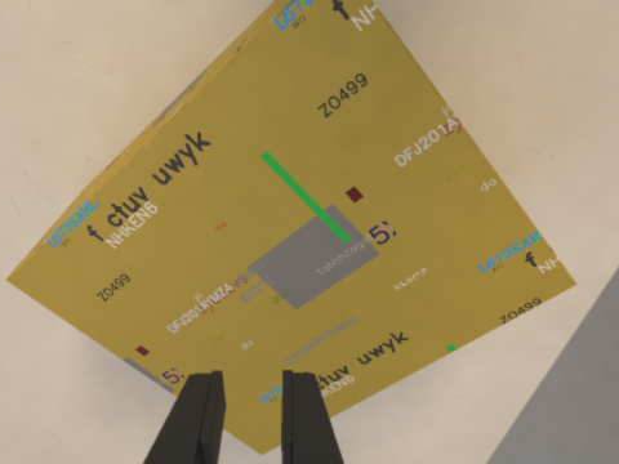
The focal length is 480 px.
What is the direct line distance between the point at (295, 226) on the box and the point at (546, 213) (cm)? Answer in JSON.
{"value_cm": 16.8}

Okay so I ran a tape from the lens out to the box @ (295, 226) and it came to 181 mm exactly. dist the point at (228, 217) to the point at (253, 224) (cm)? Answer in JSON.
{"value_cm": 1}

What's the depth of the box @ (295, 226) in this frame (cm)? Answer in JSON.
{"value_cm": 18.1}

